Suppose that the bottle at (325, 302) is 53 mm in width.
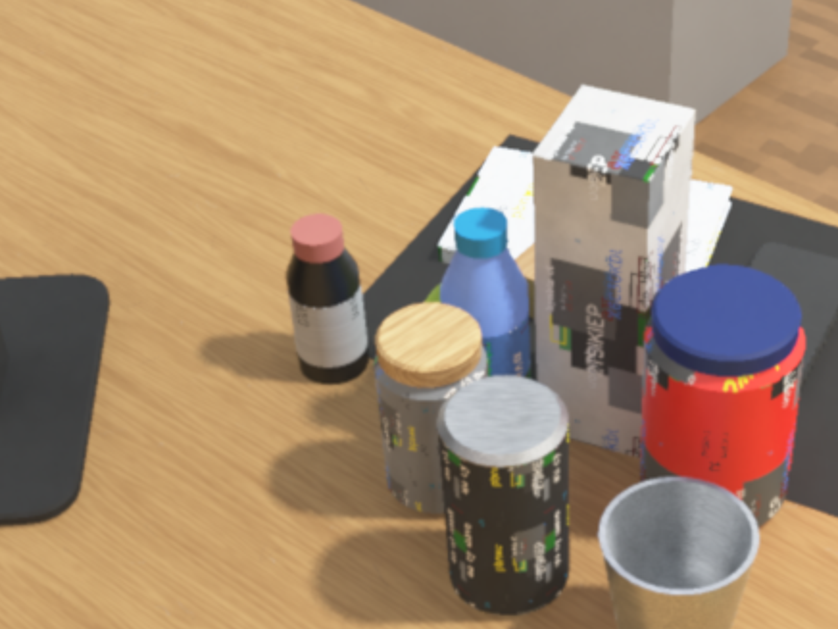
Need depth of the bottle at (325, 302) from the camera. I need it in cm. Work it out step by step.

Physical size = 5.3 cm (given)
Edges: (291, 304), (359, 294)
Size in pixels = √((359 − 291)² + (304 − 294)²) = 69 px
Focal length ≈ 1710 px
Depth = focal length × physical size ÷ size in pixels = 1710 × 5.3 ÷ 69 = 131.3 cm
